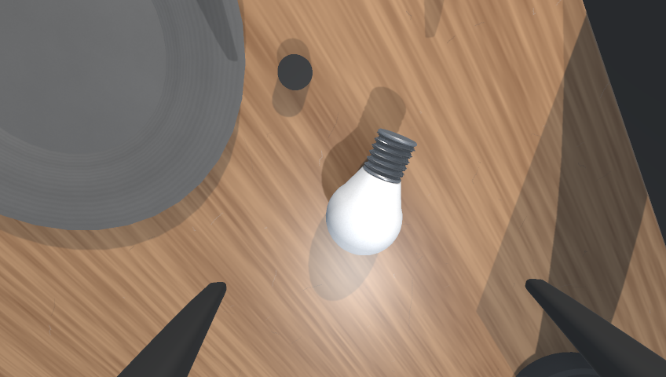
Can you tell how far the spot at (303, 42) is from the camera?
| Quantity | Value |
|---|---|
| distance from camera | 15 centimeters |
From what you told me, 15 centimeters.
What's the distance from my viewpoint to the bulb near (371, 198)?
That's 14.3 centimeters.
